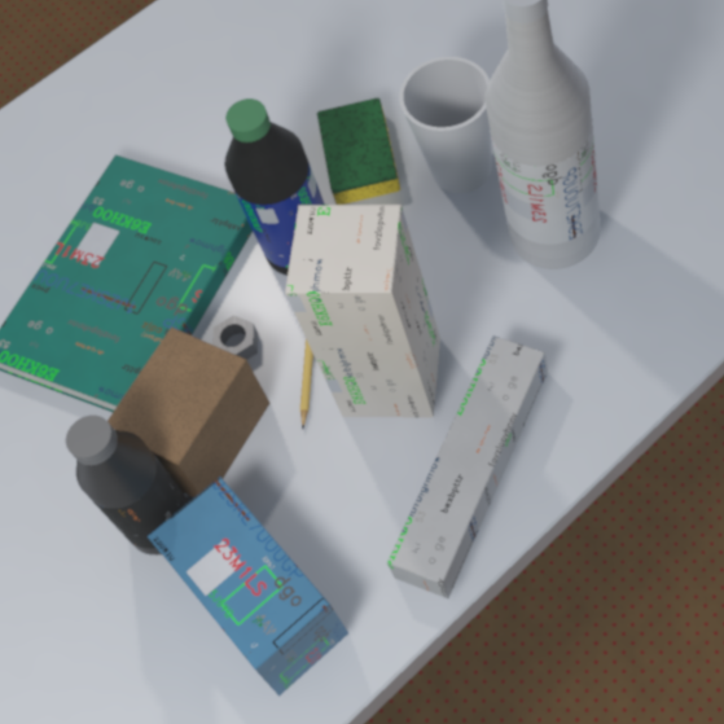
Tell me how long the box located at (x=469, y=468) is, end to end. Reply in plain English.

Along its longest axis, the box located at (x=469, y=468) measures 0.195 m.

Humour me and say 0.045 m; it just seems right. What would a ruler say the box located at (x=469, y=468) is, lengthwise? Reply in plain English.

The overall length of the box located at (x=469, y=468) works out to 0.195 m.

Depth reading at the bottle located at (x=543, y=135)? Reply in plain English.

The bottle located at (x=543, y=135) sits 1.016 m from the camera.

